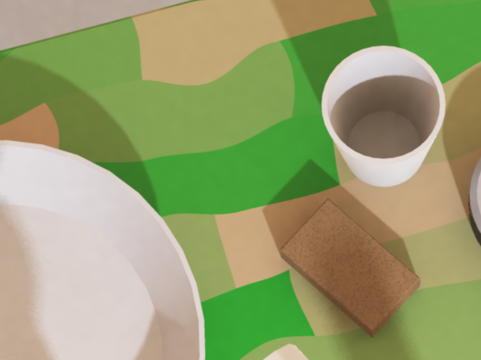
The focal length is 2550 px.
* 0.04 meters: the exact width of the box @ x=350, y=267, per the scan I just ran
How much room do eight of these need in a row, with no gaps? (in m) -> 0.32
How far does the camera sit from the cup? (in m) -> 1.37
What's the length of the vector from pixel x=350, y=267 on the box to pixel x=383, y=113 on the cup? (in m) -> 0.09
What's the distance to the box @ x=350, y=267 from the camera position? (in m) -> 1.33
